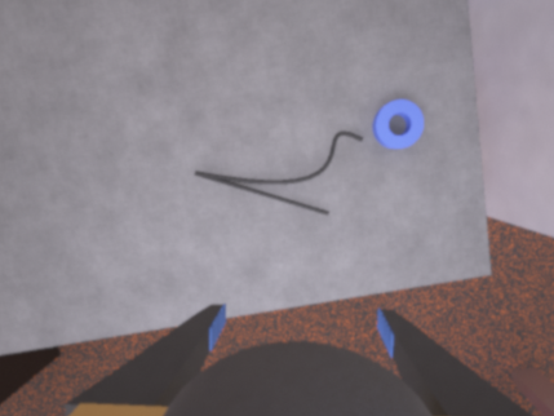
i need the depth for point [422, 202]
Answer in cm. I'd say 41.2 cm.
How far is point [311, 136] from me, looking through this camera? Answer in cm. It's 40.9 cm away.
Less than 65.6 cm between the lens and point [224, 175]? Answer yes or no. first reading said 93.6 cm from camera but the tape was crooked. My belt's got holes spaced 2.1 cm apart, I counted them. Yes.
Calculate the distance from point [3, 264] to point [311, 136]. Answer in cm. About 53.3 cm apart.
